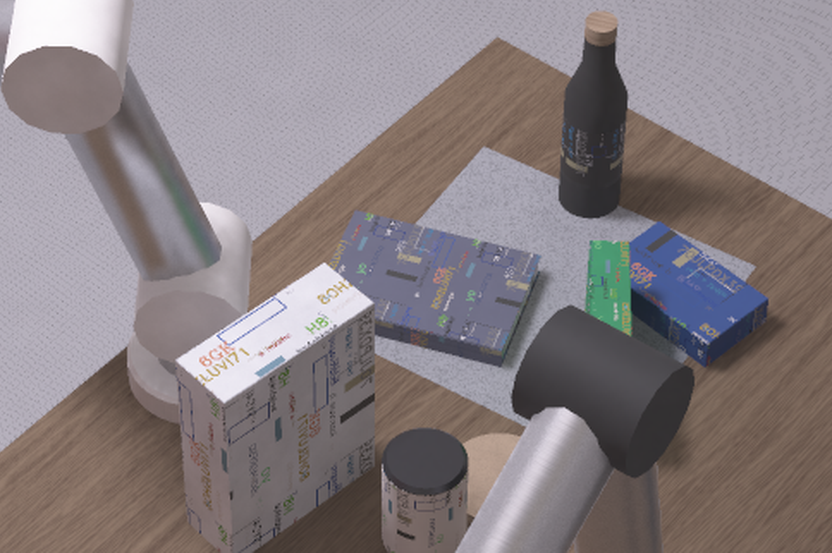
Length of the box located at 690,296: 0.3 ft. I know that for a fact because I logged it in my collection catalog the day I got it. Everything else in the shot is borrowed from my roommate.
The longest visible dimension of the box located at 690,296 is 0.3 ft.
